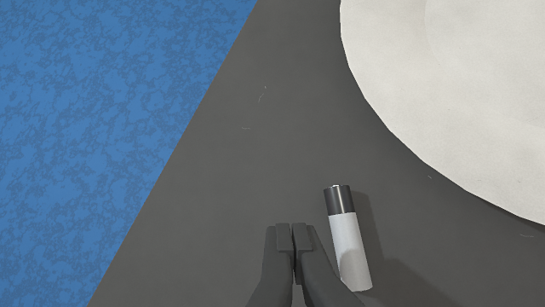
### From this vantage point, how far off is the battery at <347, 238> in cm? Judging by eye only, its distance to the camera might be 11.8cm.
12.2 centimeters

